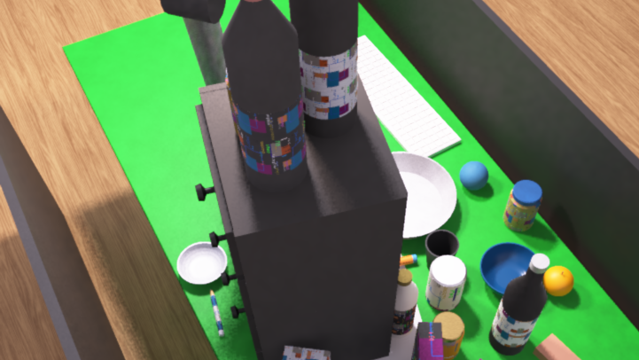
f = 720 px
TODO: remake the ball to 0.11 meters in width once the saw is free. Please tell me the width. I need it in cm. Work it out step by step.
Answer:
Distance from the camera: about 163.1 cm
Endpoints: (459, 176), (487, 176)
Apparent size = 487 - 459 = 28 px
Actual size = distance from the camera * apparent size / focal length = 163.1 * 28 / 720 = 6.3 cm
